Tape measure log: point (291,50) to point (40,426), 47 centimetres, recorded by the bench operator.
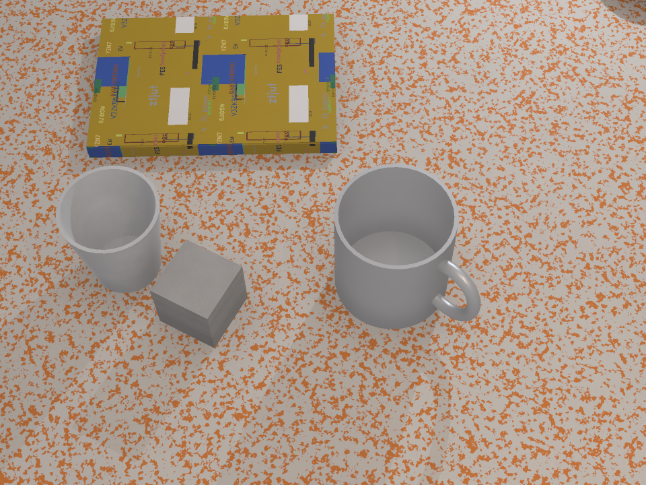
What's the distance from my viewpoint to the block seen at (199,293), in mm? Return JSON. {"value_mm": 919}
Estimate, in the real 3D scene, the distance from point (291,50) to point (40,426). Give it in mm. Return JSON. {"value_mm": 470}
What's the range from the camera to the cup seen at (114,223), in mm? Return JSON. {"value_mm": 998}
